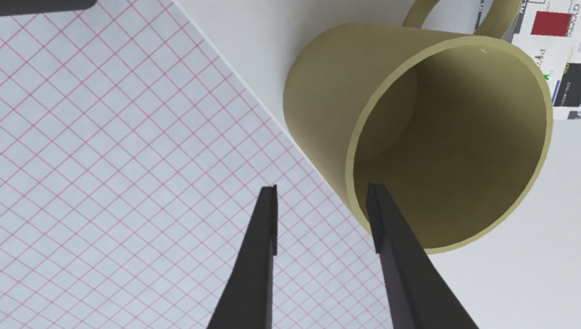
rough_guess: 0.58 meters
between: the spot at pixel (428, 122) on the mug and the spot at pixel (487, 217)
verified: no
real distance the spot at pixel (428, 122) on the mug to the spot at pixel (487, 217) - 0.08 meters
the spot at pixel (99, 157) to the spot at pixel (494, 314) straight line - 0.999 meters
